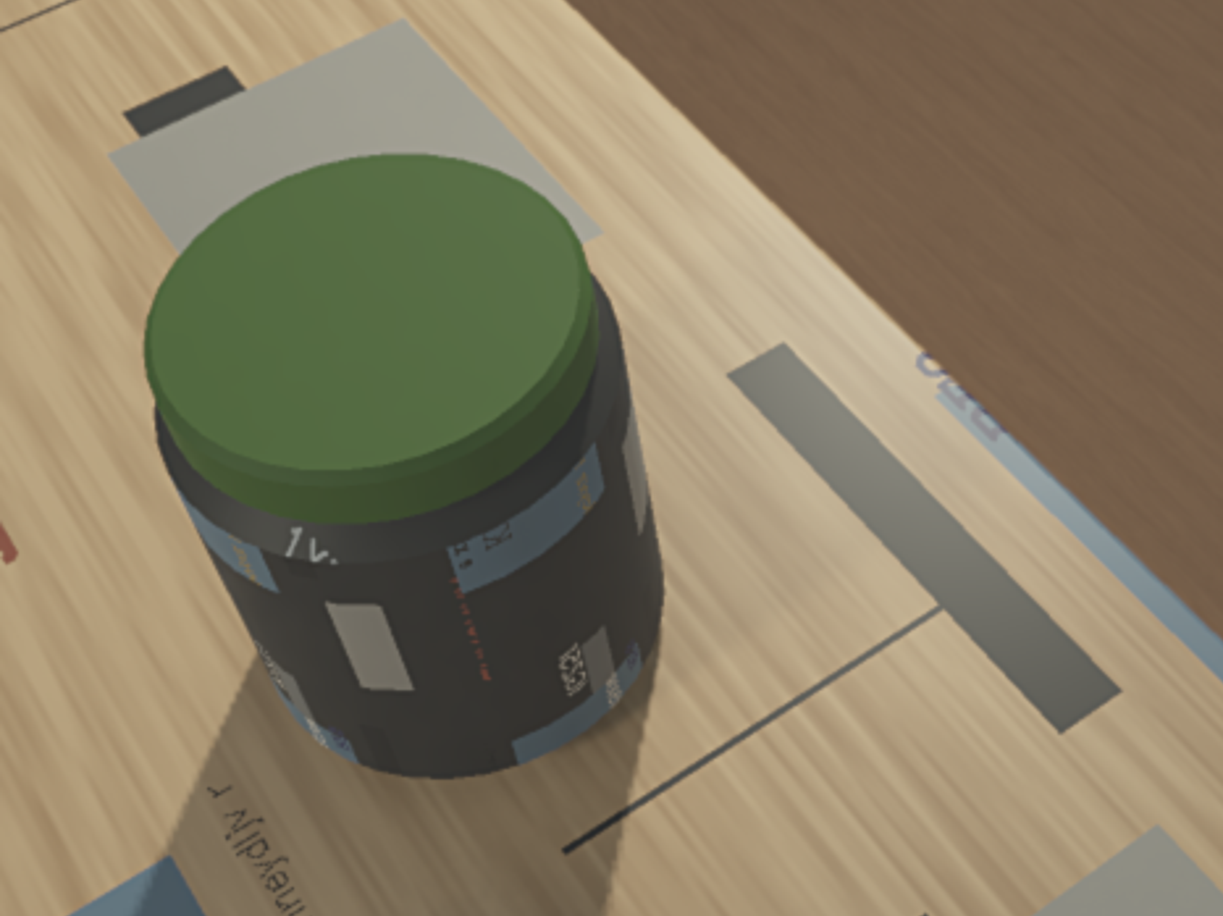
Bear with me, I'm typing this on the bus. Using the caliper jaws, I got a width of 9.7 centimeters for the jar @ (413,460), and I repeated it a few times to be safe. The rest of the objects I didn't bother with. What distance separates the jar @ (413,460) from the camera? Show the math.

Physical size ≈ 9.7 cm (as stated)
Edge pixels: (216, 564), (624, 360)
Size in the image = √((624 − 216)² + (564 − 360)²) = 456 px
Focal length ≈ 1930 px
Depth = focal length × physical size ÷ size in the image = 1930 × 9.7 ÷ 456 = 41.1 cm
